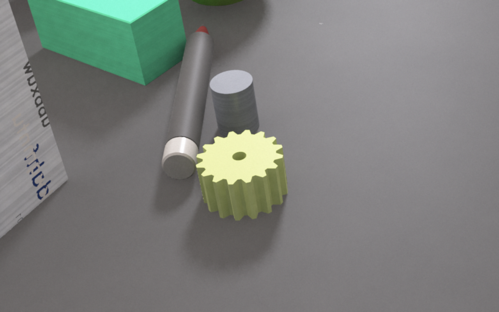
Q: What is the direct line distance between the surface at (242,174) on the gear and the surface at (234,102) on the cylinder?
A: 6 cm
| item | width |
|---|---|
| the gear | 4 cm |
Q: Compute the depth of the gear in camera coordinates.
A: 39 cm
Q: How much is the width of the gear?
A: 4 cm
